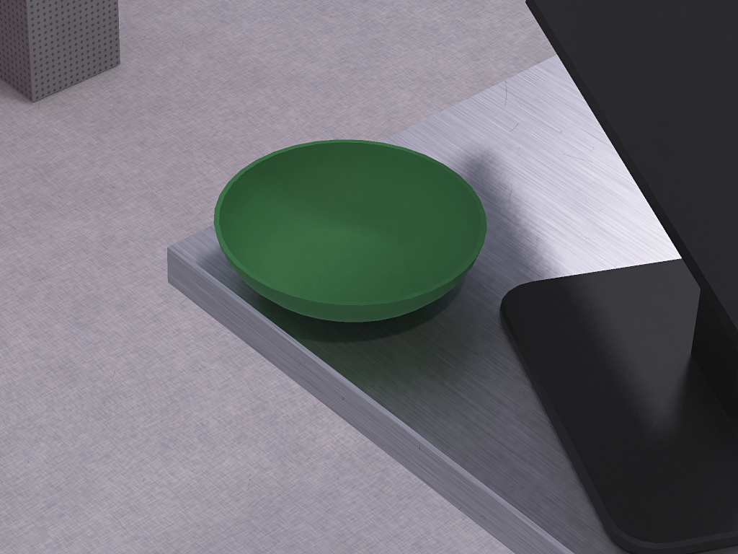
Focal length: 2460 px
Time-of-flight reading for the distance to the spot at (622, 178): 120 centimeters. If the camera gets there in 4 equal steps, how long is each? It works out to 30 centimeters.
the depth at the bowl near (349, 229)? It's 116 centimeters away.
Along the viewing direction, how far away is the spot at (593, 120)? The camera is 124 centimeters from the spot at (593, 120).
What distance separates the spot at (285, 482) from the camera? 191 centimeters from the camera.
